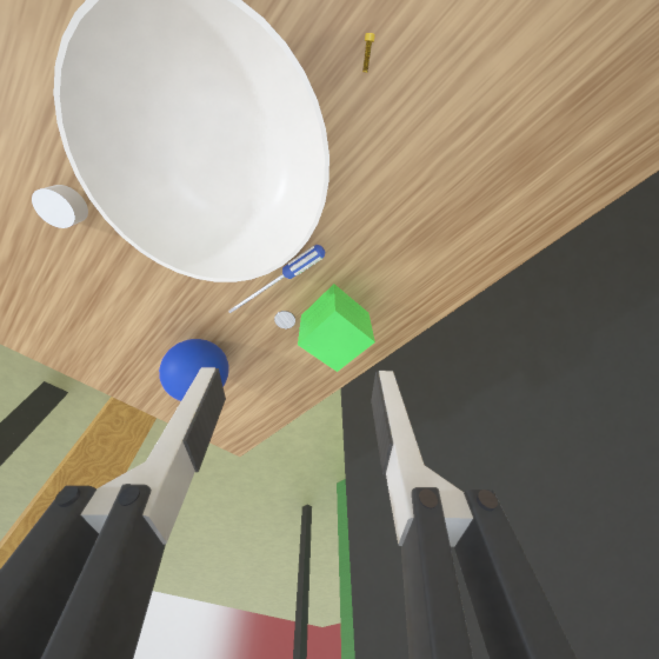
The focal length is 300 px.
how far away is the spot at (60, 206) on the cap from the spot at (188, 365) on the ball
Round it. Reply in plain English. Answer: The Euclidean distance from the spot at (188, 365) on the ball to the spot at (60, 206) on the cap measures 16 cm.
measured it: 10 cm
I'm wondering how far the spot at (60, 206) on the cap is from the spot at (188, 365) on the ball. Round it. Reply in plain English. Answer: A string stretched from the spot at (188, 365) on the ball to the spot at (60, 206) on the cap would measure 10 cm.
